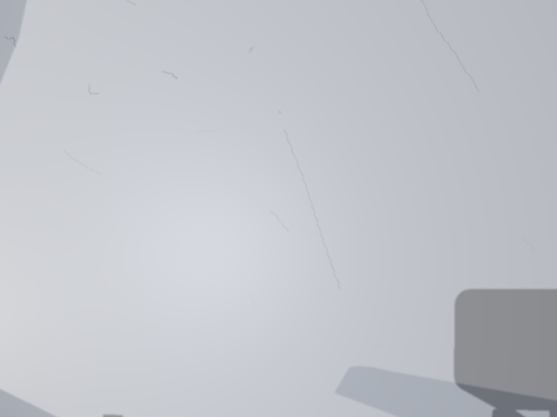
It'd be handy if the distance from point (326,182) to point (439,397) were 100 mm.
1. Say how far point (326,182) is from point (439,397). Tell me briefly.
The straight-line distance between point (326,182) and point (439,397) is 75 mm.
